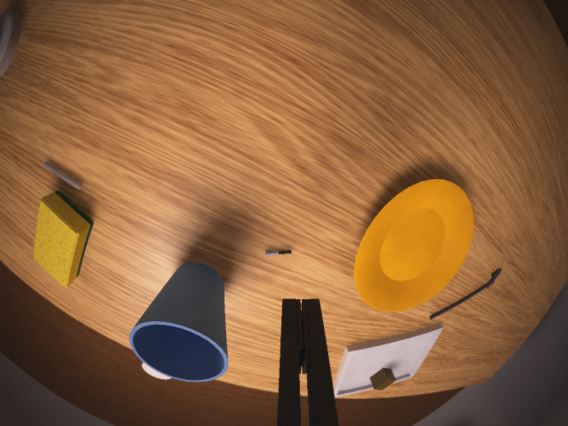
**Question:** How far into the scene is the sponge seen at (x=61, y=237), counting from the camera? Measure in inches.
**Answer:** Around 6.4 inches

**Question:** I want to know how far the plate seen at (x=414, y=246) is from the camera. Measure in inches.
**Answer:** Around 9.2 inches

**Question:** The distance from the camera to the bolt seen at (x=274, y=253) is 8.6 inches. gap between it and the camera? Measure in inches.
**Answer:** 8.6 inches

